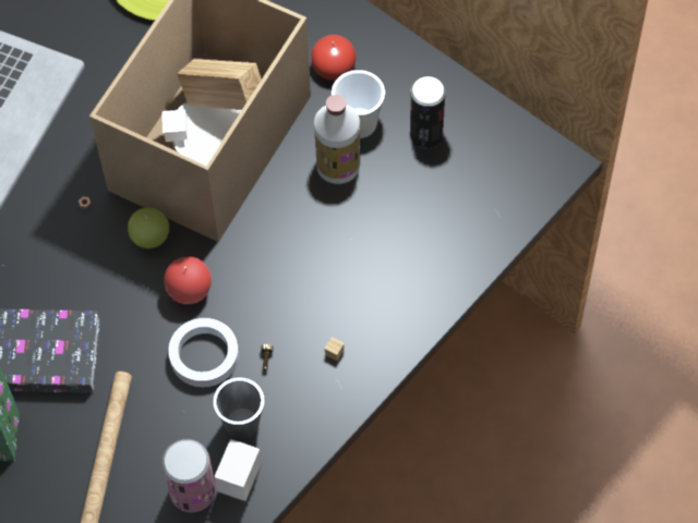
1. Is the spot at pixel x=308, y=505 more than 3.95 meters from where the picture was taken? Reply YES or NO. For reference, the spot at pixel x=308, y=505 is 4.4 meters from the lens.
YES
